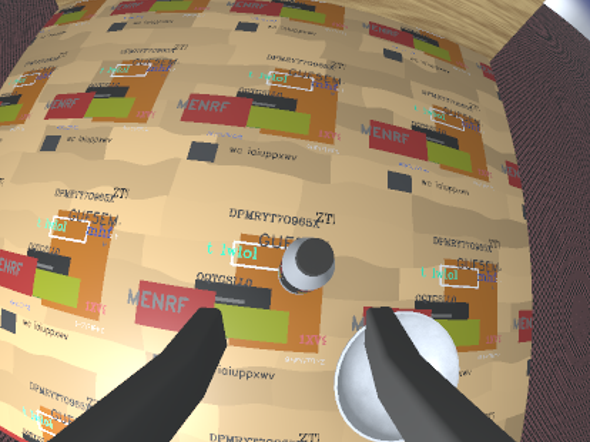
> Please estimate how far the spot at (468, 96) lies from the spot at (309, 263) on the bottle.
~48 cm.
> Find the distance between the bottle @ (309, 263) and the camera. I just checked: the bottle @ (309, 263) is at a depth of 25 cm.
25 cm.
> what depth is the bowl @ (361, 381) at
~32.7 cm.
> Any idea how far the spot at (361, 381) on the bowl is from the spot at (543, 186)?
~186.9 cm.
